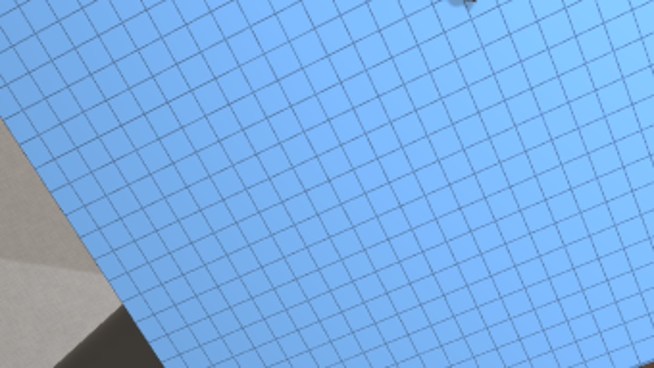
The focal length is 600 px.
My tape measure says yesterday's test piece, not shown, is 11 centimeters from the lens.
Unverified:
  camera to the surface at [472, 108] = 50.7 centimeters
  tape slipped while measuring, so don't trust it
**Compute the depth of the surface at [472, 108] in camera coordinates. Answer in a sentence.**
It's 30.8 centimeters away.

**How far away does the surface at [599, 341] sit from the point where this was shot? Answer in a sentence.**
The surface at [599, 341] sits about 32.8 centimeters away.

